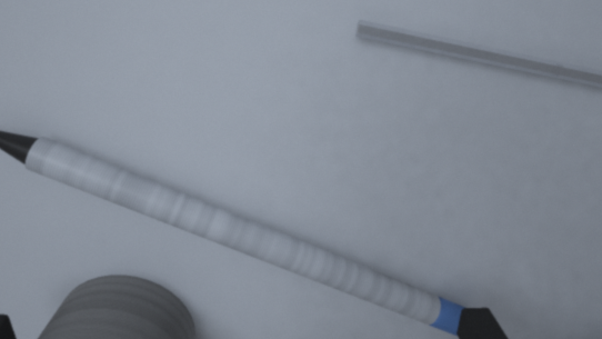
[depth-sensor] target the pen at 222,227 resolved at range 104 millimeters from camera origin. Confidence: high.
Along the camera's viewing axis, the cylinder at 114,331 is 99 millimeters out.
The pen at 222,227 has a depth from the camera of 104 millimeters.
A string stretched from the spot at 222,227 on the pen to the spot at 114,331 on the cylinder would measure 34 millimeters.
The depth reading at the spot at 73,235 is 112 millimeters.
